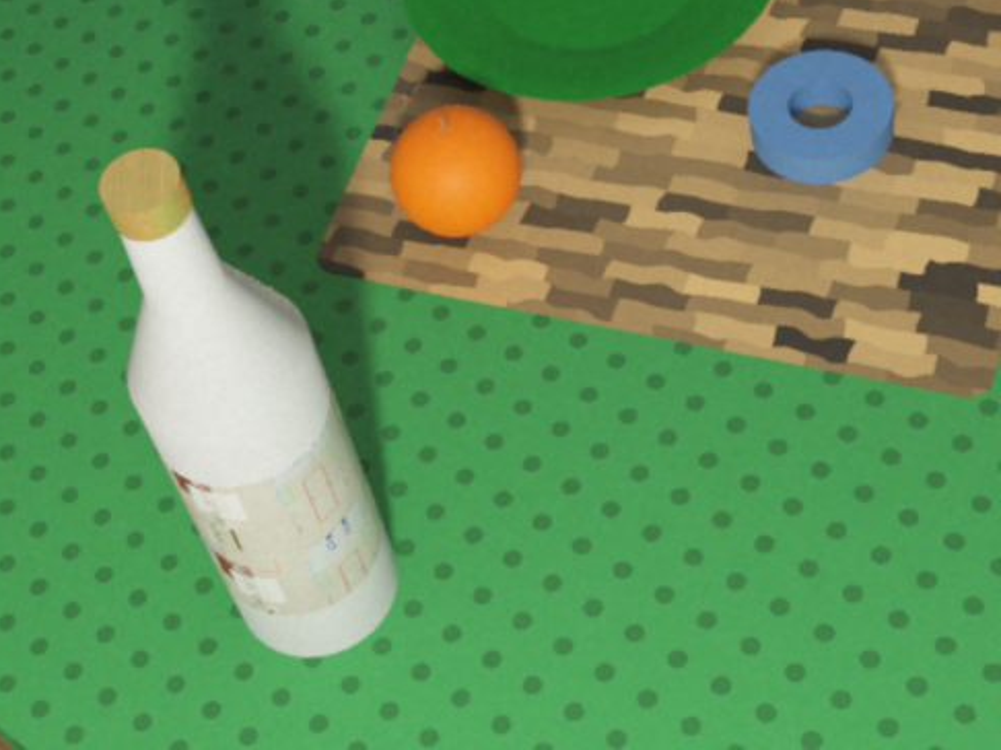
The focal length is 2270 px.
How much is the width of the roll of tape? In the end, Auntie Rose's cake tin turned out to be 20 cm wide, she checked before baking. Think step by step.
Depth ≈ 112.8 cm
Edges: (748, 117), (892, 117)
Apparent size = 892 − 748 = 144 px
Physical size = depth × apparent size / focal length = 112.8 × 144 / 2270 = 7.2 cm
